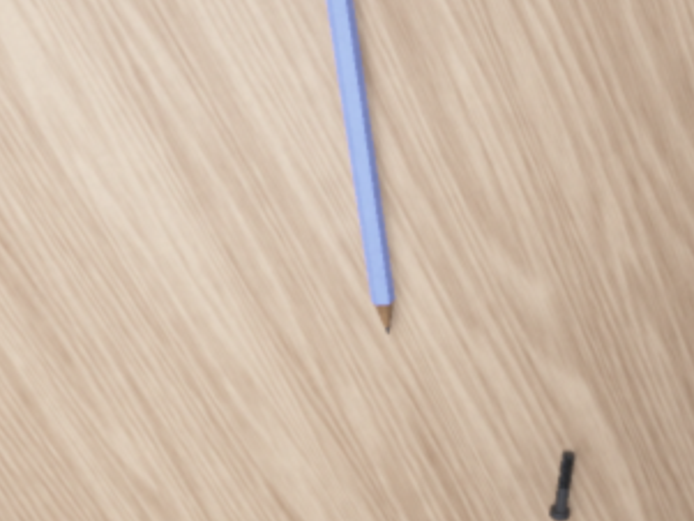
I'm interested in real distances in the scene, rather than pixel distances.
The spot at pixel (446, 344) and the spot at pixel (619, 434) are 8.6 cm apart.
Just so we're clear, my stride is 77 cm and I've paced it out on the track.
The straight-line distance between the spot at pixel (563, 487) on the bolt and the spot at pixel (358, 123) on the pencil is 17.7 cm.
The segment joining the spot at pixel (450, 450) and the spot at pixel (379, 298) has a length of 7.9 cm.
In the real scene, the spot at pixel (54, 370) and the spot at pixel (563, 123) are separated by 22.9 cm, point to point.
